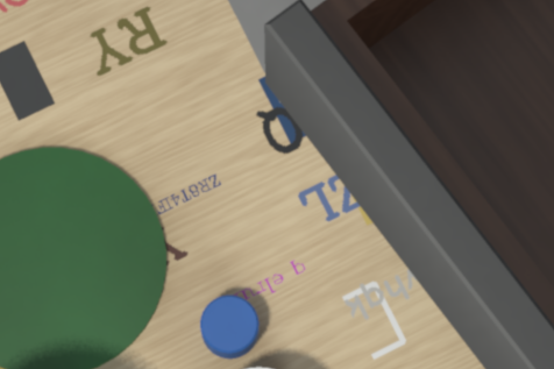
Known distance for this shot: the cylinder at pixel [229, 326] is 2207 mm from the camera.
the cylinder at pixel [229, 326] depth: 2207 mm
